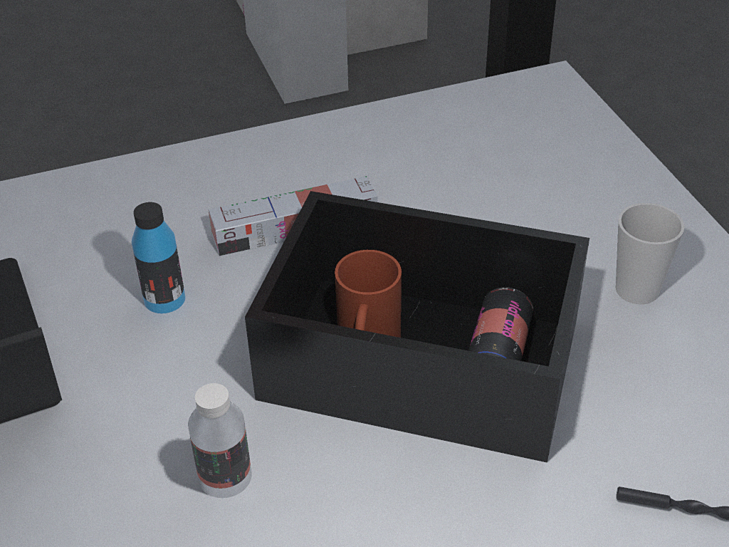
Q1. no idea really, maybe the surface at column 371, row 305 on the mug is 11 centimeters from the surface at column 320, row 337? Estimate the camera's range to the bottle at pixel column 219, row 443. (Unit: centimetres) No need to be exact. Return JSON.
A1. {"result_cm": 97}

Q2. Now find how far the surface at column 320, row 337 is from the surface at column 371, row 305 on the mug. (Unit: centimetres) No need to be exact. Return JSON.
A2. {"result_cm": 9}

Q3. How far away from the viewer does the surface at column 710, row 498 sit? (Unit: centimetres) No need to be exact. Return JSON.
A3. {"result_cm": 102}

